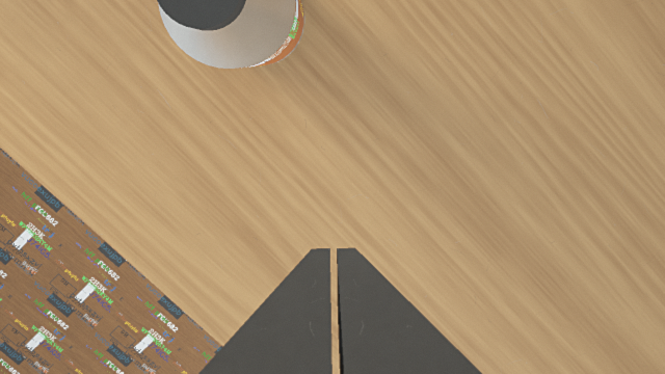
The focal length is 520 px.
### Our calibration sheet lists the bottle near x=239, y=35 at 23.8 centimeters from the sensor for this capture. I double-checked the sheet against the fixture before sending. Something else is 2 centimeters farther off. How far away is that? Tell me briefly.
It works out to 25.8 centimeters.

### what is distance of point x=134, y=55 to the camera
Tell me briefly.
That's 39.5 centimeters.

